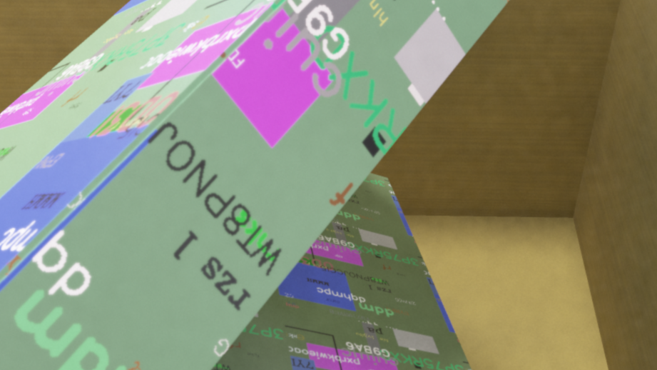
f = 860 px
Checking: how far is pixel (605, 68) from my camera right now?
Approximately 36.4 centimetres
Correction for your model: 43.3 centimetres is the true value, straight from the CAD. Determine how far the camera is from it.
43.3 centimetres
